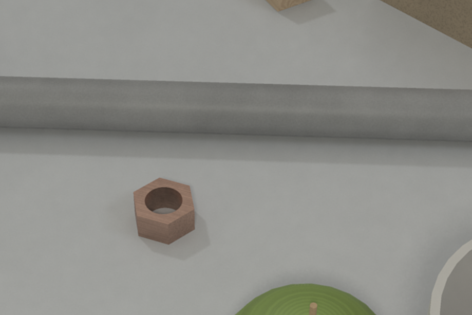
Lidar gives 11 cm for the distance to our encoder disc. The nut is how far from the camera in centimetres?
51.1
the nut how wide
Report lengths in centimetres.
2.6
